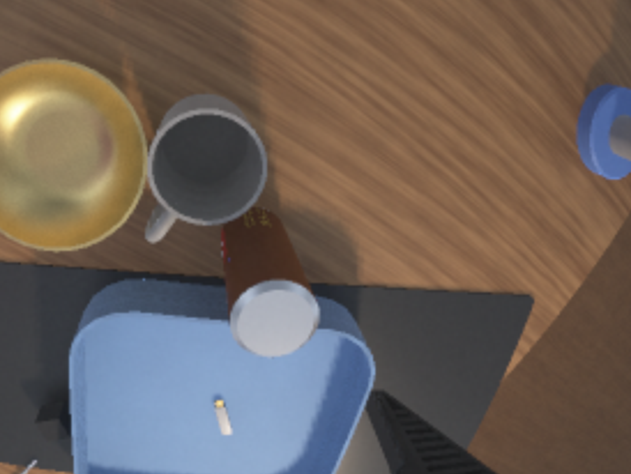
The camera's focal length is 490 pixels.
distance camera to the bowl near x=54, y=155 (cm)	33.4
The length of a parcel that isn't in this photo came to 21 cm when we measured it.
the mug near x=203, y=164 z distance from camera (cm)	36.5
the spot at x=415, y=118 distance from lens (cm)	39.4
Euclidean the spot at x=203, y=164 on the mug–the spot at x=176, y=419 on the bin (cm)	25.9
